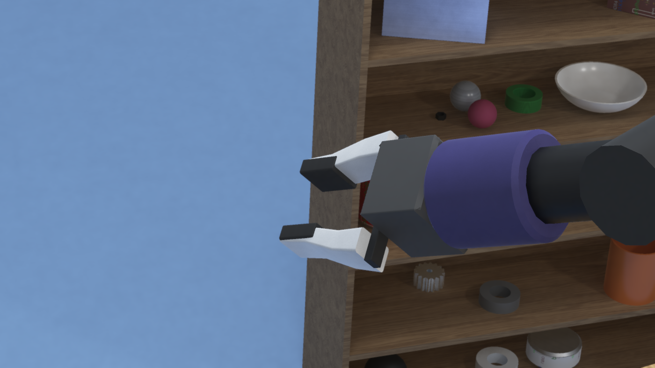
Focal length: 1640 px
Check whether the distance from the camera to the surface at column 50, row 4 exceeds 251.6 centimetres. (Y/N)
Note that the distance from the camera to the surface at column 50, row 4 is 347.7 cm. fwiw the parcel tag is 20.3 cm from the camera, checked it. Y.
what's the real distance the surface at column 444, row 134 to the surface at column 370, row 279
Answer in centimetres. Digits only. 32.2
